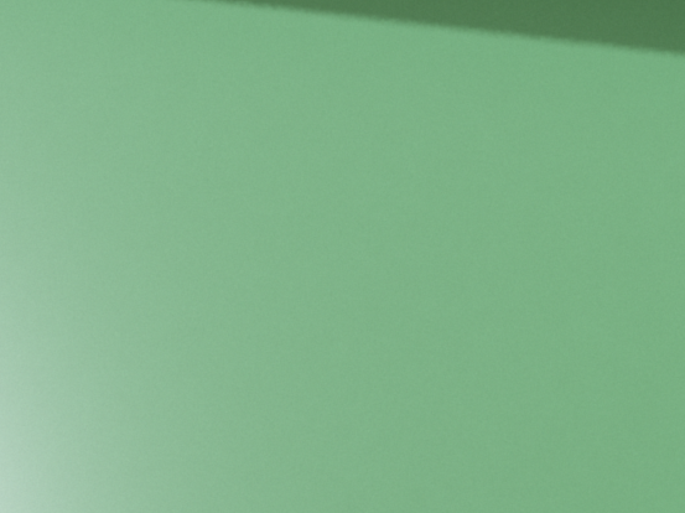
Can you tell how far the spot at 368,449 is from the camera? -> 37.7 cm.
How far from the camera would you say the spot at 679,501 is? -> 36.8 cm.
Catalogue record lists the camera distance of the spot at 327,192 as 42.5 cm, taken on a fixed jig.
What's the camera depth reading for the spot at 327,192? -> 42.5 cm.
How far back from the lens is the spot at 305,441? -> 37.9 cm.
